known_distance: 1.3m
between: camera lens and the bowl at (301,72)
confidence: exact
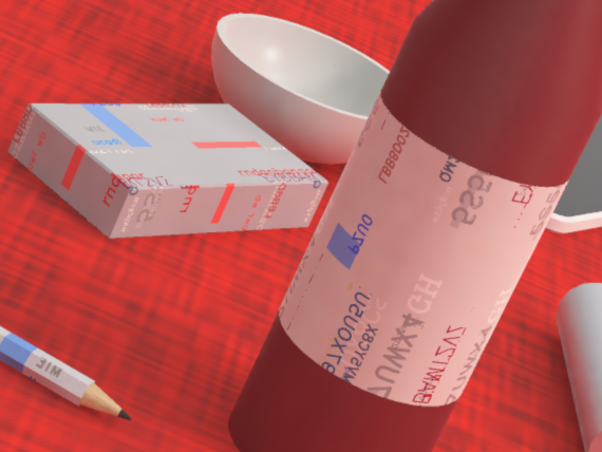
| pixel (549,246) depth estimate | 1.283m |
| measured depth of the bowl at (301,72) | 1.3m |
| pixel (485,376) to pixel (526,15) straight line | 0.275m |
